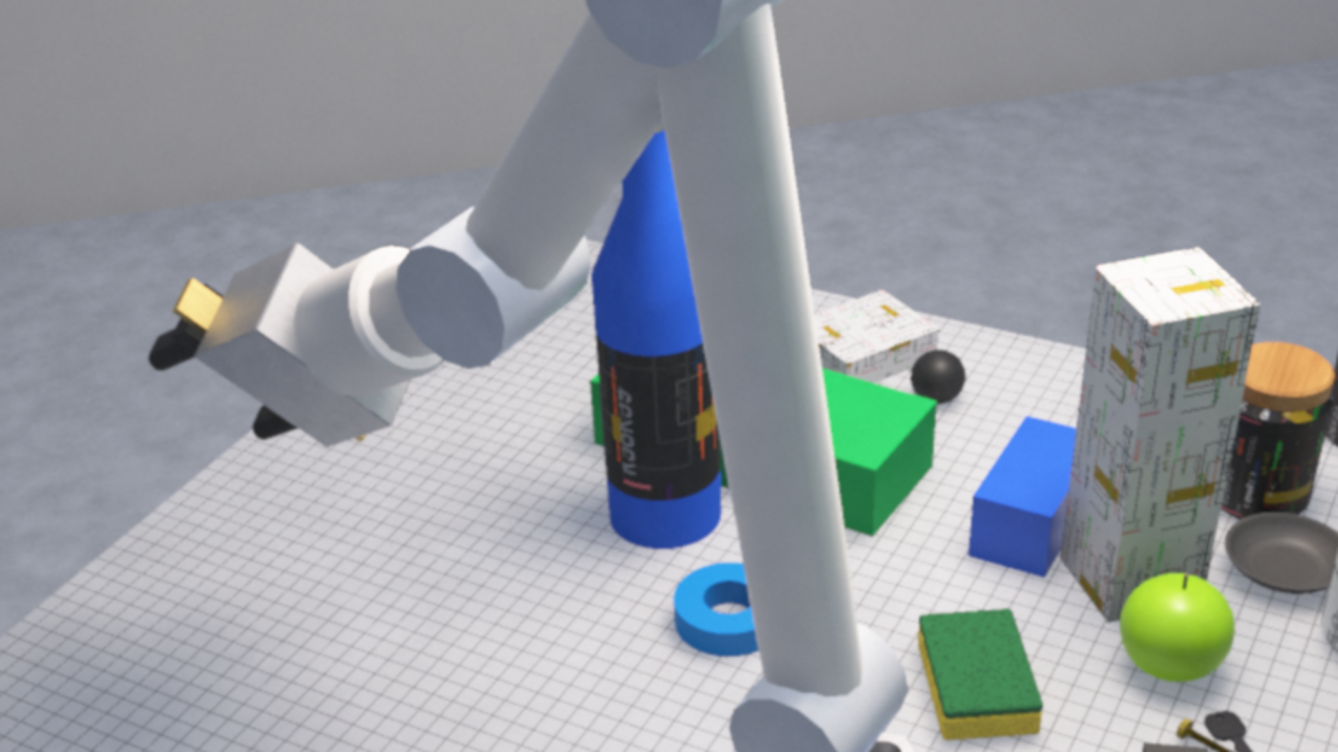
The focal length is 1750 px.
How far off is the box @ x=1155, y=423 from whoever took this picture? 0.983m
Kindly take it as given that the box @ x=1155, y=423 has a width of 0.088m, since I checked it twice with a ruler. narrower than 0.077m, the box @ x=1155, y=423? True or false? false
